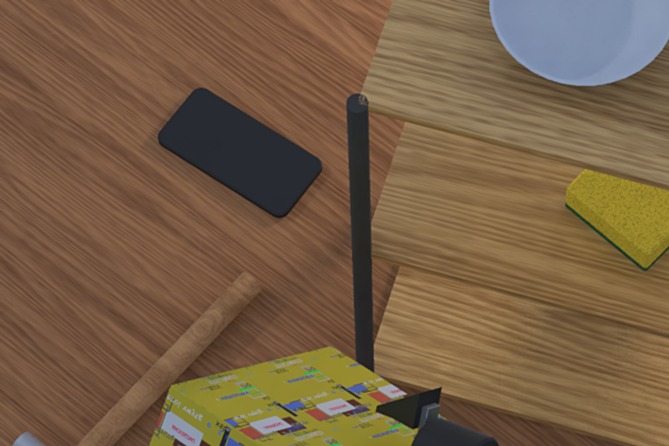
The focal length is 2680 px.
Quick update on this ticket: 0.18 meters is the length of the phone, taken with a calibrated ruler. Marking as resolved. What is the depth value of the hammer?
The camera is 2.9 meters from the hammer.
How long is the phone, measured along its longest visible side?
0.18 meters end to end.
